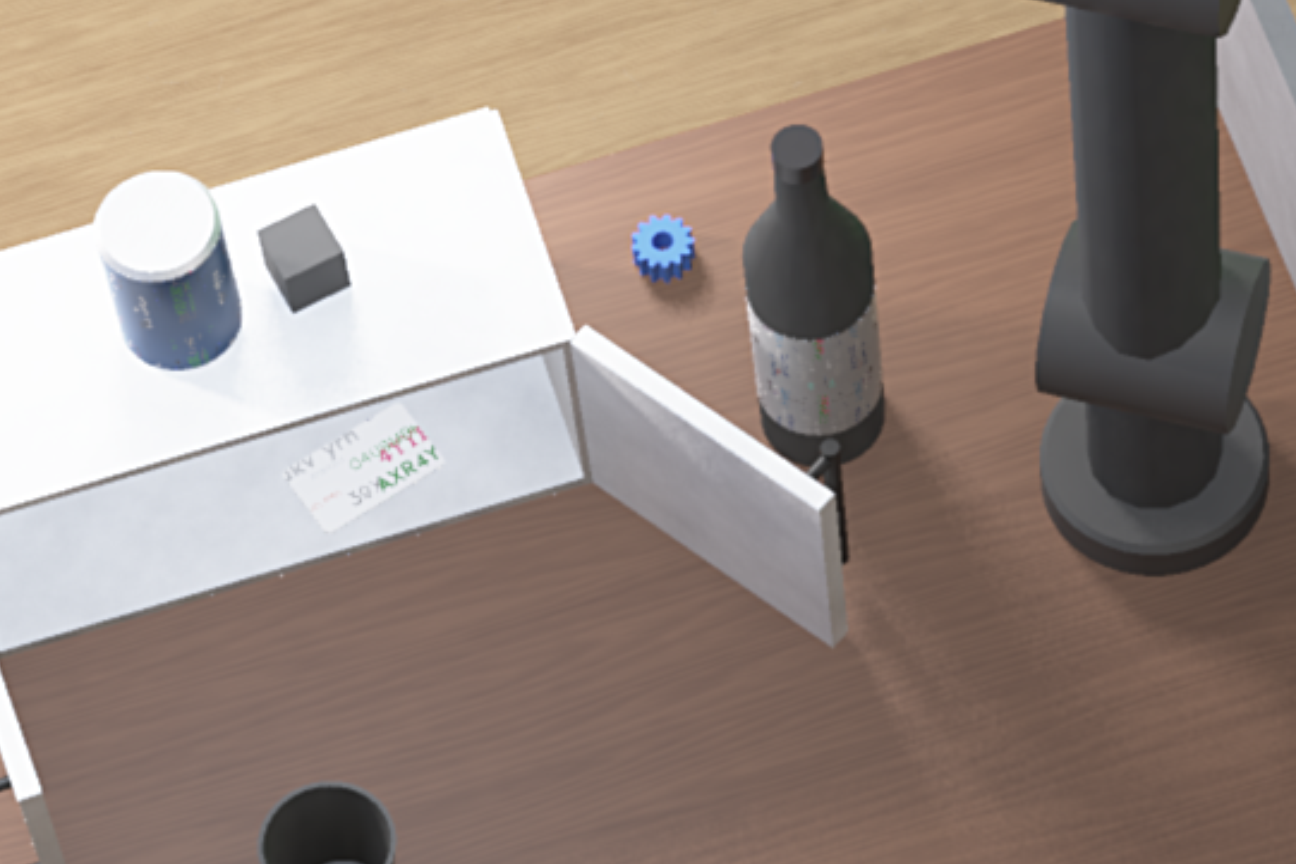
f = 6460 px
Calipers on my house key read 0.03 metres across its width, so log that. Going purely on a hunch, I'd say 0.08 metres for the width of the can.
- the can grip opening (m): 0.07
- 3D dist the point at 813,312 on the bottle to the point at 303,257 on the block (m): 0.3
